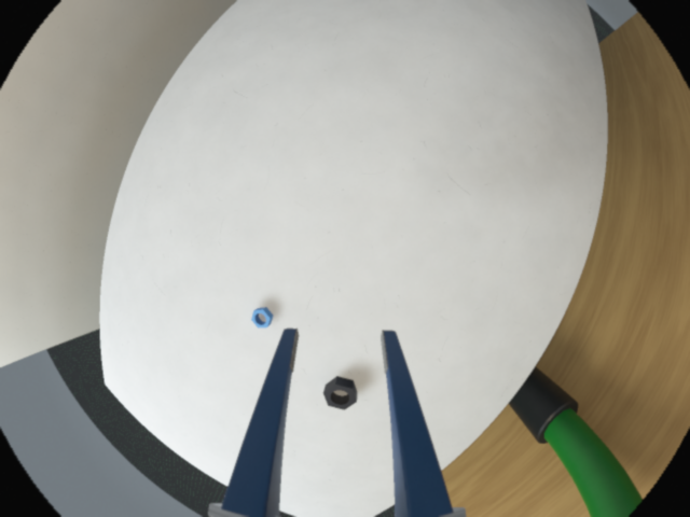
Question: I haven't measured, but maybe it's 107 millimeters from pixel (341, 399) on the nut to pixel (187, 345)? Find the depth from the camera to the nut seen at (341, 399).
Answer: approx. 231 millimeters

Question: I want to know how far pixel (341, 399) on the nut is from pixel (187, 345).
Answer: approx. 208 millimeters

